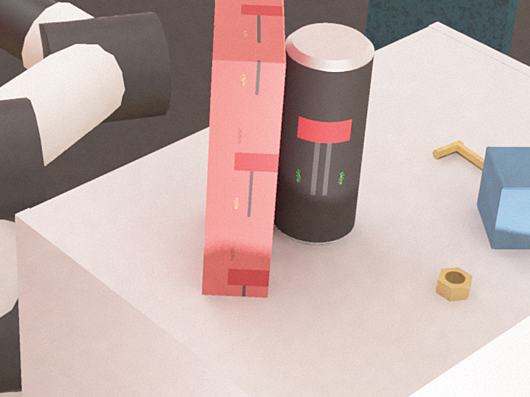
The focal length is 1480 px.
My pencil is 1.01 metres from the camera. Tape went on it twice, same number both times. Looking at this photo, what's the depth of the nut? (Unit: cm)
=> The camera is 88.3 cm from the nut.
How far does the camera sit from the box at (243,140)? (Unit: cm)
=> Depth: 82.1 cm.
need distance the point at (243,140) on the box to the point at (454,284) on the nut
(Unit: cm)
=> Roughly 16.6 cm in a straight line.
